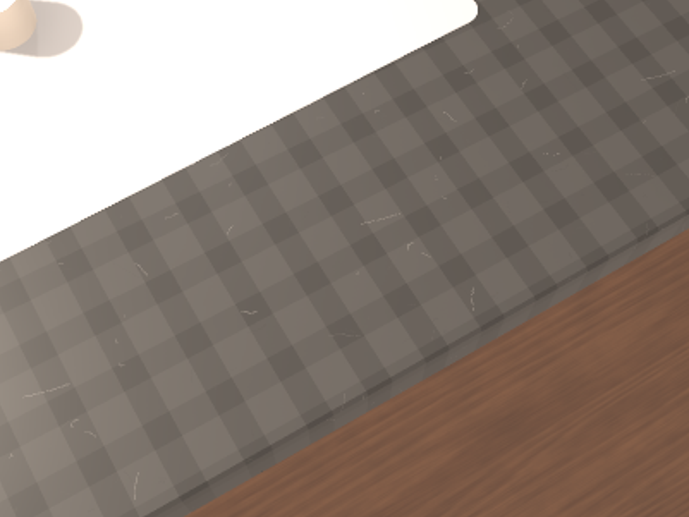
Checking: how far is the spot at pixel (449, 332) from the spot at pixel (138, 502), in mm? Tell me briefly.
About 157 mm, straight-line.
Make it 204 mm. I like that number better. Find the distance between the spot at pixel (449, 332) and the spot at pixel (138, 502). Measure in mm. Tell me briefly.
About 157 mm.
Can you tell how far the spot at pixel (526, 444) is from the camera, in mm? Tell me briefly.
The depth is 1231 mm.
